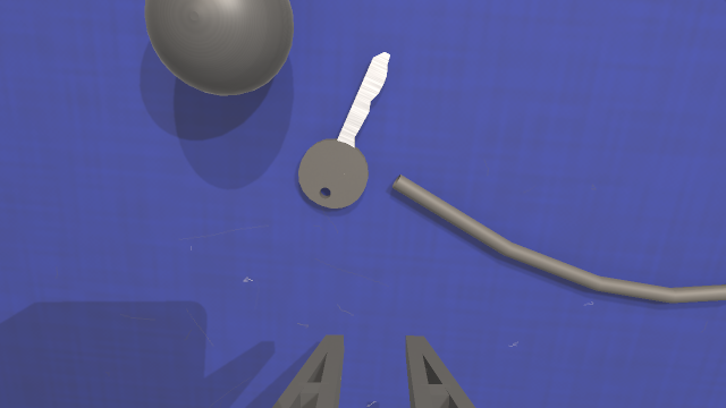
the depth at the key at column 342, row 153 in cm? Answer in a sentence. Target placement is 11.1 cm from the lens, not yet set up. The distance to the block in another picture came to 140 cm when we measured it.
The key at column 342, row 153 sits about 15.5 centimetres away.
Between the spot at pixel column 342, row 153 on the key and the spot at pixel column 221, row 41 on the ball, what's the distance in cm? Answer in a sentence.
It comes to 5.5 centimetres.
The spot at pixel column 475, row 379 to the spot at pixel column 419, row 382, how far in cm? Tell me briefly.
About 9.7 centimetres.
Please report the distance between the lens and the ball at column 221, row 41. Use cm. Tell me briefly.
Maybe 11.3 centimetres.
